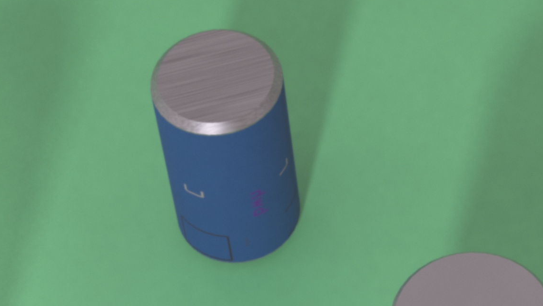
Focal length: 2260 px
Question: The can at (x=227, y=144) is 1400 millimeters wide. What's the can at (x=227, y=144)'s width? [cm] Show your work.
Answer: 1400 millimeters can't be right, so I'll go by the picture.
Distance from the camera ≈ 114.1 cm
Opposite edges: (164, 157), (290, 134)
Span in pixels = sqrt((290 - 164)^2 + (157 - 134)^2) = 128 px
Physical span = distance from the camera * span in pixels / focal length = 114.1 * 128 / 2260 = 6.5 cm
